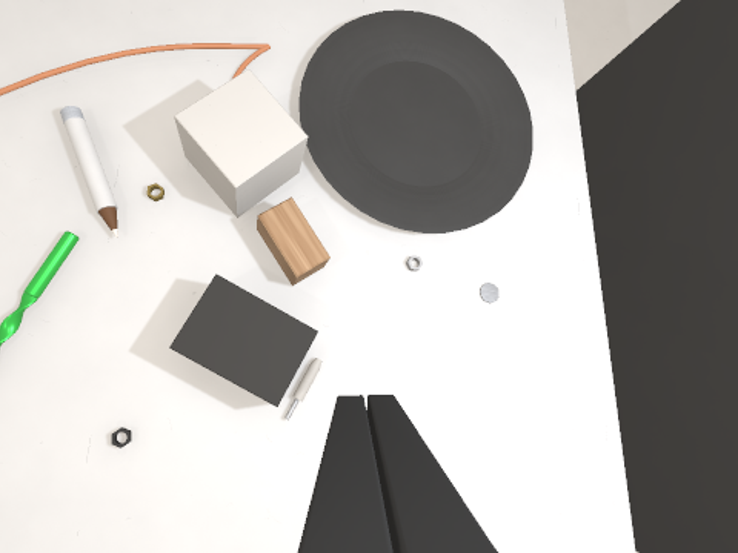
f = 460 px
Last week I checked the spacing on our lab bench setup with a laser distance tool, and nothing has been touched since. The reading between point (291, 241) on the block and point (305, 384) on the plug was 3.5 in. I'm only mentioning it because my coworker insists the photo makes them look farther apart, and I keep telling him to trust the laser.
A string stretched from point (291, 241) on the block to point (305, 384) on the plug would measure 3.5 in.
